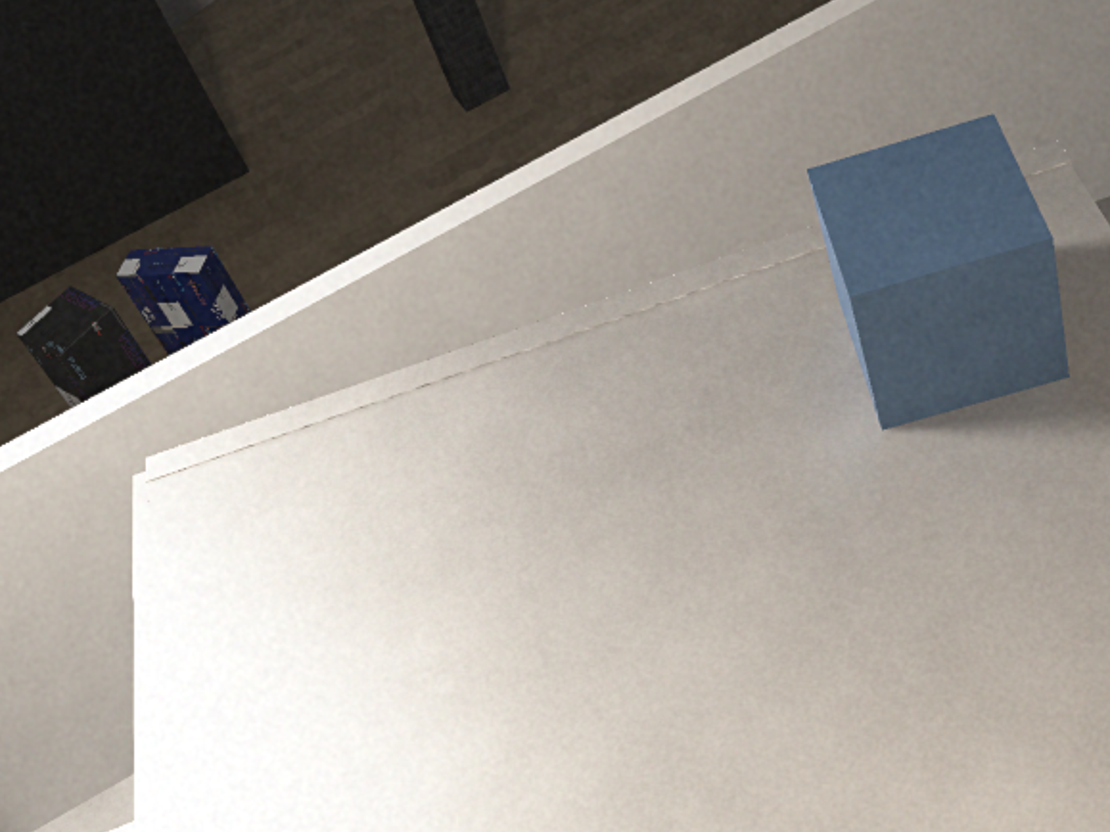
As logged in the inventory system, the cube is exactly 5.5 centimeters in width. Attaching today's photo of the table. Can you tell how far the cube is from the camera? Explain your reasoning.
True size = 5.5 cm (as stated)
Opposite edges: (841, 299), (1051, 239)
Size in the image = √((1051 − 841)² + (299 − 239)²) = 218 px
Focal length ≈ 1750 px
Depth = focal length × true size ÷ size in the image = 1750 × 5.5 ÷ 218 = 44.2 cm
